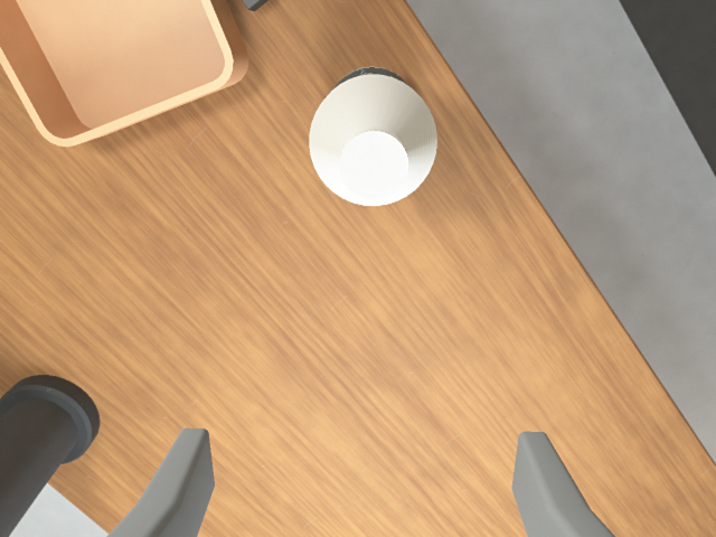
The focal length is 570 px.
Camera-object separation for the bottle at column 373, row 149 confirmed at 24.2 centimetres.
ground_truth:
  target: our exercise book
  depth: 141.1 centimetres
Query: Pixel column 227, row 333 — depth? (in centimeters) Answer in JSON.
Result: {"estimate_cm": 50.5}
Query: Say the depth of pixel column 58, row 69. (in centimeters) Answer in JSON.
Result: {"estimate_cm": 42.3}
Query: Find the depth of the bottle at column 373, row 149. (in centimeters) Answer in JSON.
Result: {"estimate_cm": 24.2}
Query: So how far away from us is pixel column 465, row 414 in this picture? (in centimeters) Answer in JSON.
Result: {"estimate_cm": 53.2}
